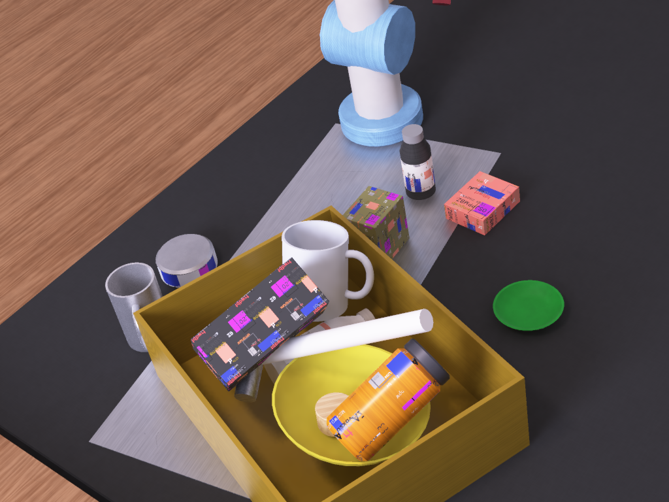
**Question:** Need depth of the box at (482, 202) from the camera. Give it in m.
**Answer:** 1.65

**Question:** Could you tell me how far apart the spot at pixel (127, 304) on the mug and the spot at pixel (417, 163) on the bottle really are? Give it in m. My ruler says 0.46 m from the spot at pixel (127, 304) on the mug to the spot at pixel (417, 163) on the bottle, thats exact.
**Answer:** 0.46

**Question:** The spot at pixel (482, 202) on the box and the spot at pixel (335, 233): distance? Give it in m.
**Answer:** 0.26

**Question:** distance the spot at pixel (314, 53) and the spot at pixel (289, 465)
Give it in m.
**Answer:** 2.35

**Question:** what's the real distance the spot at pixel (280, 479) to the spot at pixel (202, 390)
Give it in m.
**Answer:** 0.19

